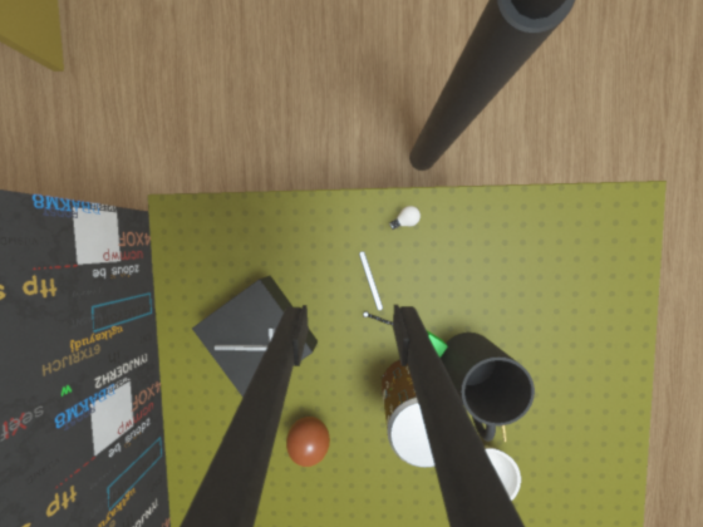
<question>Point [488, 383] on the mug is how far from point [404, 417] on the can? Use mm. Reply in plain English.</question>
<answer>That's roughly 155 mm.</answer>
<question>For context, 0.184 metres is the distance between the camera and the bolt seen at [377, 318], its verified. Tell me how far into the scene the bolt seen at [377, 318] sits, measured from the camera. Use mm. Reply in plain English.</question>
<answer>From what you told me, 184 mm.</answer>
